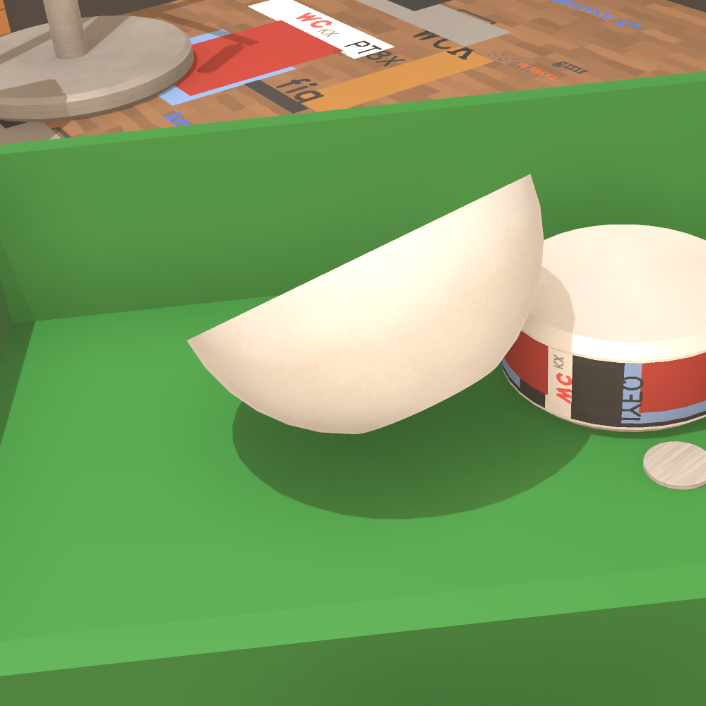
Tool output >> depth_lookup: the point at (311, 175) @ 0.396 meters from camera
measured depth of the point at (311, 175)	0.396 meters.
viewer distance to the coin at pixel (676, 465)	0.325 meters.
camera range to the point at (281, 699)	0.209 meters.
